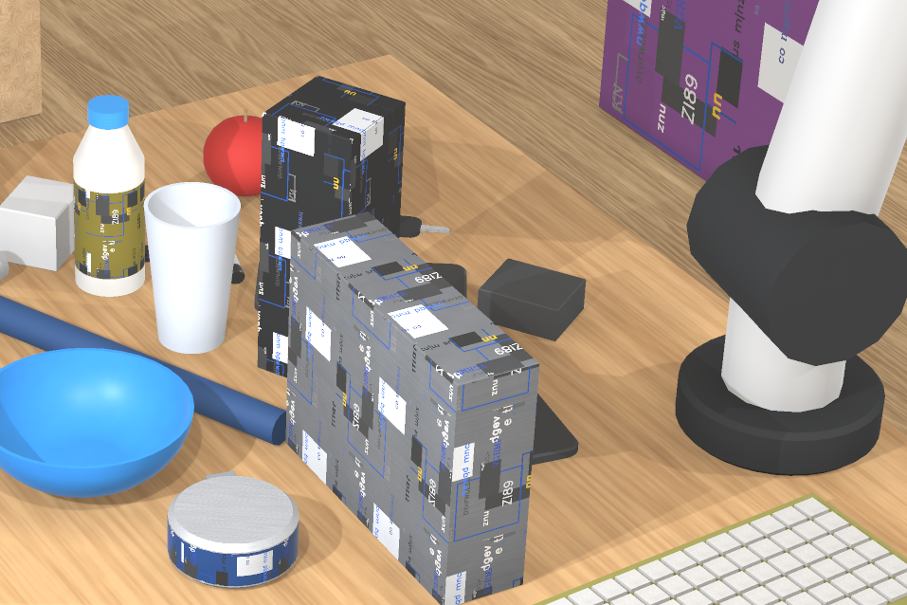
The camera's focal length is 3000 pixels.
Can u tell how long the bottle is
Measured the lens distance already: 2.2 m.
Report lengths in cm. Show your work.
Depth = 220.0 cm (your figure)
Opposite edges: (108, 95), (108, 296)
Apparent span = 296 - 95 = 201 px
True span = depth · apparent span / focal length = 220.0 · 201 / 3000 = 14.7 cm
